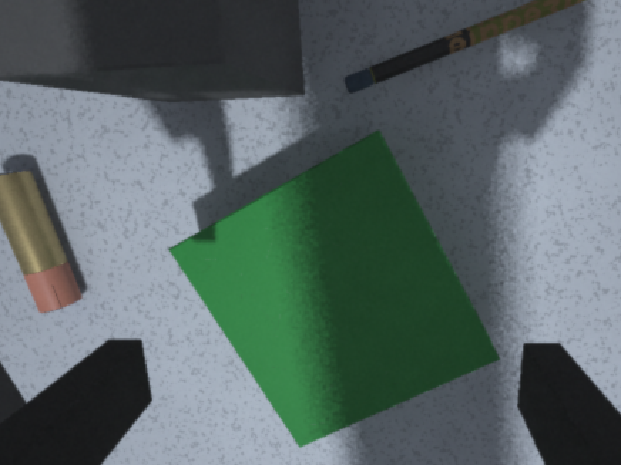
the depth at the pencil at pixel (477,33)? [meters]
0.165 meters

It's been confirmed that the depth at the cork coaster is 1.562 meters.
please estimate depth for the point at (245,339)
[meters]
0.188 meters

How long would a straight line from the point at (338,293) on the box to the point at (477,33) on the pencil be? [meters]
0.119 meters

